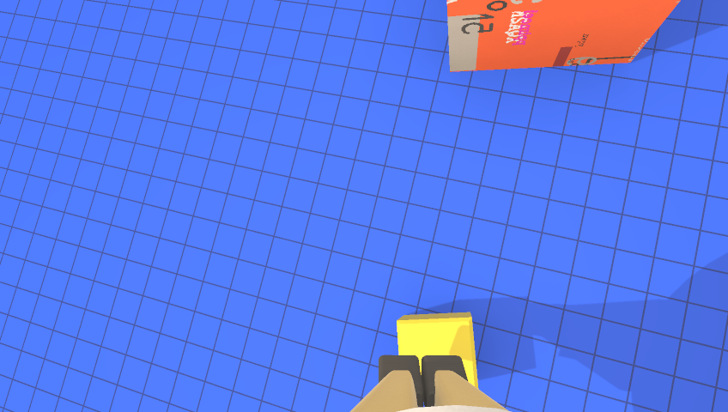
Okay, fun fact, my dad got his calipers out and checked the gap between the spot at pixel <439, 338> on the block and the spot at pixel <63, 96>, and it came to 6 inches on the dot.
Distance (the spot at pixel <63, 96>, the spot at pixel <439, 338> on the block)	6 inches
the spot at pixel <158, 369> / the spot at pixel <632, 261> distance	6 inches
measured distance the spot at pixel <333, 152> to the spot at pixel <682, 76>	4 inches
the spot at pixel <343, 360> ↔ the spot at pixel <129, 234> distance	3 inches
